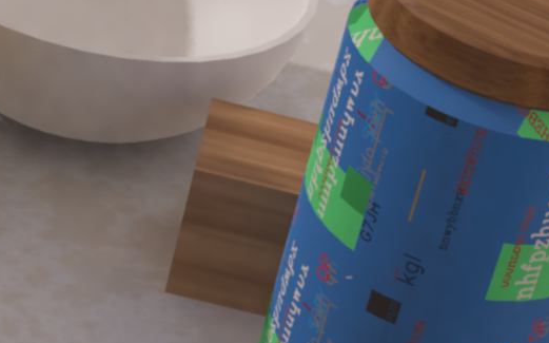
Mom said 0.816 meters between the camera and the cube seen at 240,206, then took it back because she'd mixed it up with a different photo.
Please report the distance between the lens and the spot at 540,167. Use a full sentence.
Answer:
Seen from the camera, the spot at 540,167 lies at a depth of 0.562 meters.
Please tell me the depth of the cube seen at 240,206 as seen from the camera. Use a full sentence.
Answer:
The camera depth at the cube seen at 240,206 is 0.684 meters.
